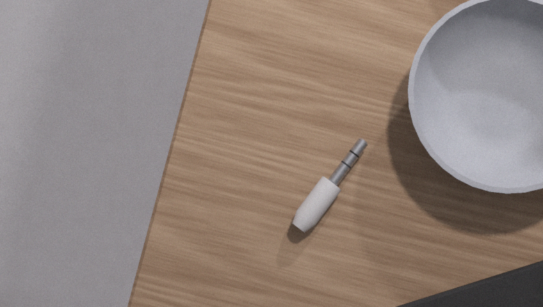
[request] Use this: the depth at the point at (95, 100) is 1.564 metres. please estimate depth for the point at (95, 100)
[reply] 1.564 metres.
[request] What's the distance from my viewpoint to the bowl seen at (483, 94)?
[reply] 0.77 metres.
